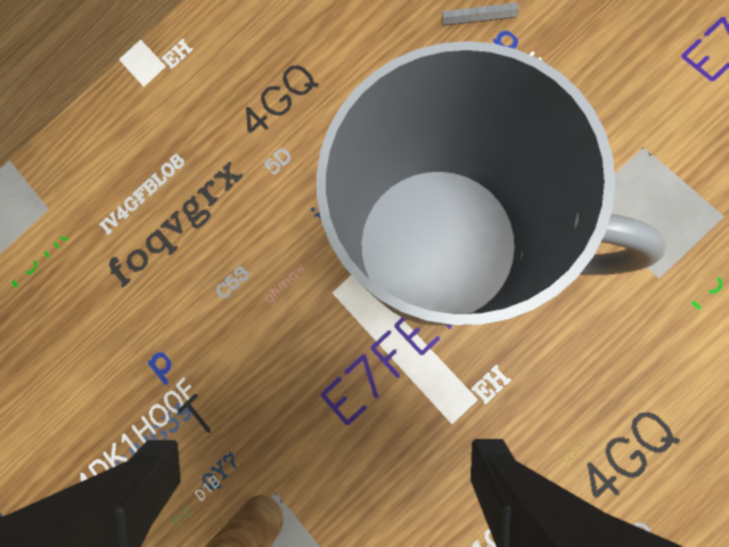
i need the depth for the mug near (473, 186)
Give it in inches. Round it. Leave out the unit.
10
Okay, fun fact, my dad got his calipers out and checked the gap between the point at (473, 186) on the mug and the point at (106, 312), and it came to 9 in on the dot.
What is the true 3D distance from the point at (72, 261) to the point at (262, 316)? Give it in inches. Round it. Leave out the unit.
5
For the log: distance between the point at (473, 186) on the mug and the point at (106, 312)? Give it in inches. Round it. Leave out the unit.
9
